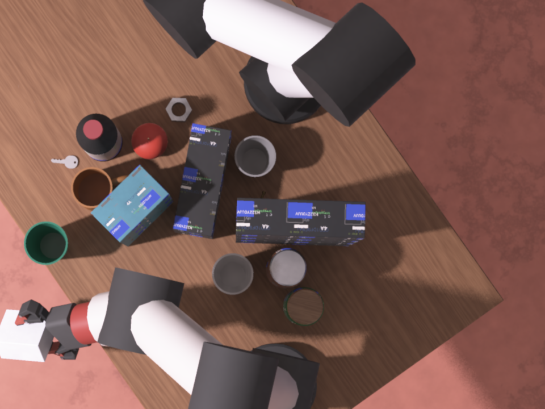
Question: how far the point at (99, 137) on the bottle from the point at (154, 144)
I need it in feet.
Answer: 0.4

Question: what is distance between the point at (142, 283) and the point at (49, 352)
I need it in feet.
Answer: 0.9

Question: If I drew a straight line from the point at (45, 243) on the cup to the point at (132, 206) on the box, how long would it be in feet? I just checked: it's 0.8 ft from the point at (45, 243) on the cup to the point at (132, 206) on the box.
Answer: 0.8

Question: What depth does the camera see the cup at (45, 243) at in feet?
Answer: 8

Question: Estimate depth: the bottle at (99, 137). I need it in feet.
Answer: 7.5

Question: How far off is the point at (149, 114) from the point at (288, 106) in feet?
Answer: 0.9

